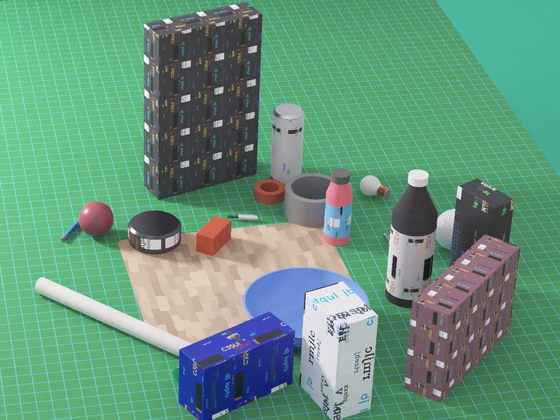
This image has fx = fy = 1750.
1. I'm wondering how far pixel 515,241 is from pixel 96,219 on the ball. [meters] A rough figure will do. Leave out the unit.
0.7
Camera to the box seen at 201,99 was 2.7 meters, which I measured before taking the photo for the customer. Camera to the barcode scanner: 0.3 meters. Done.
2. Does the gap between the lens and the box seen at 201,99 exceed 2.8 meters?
no
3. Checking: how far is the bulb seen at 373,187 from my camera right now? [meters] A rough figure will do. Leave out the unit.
2.8
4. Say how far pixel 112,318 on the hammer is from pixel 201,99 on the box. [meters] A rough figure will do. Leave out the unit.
0.4
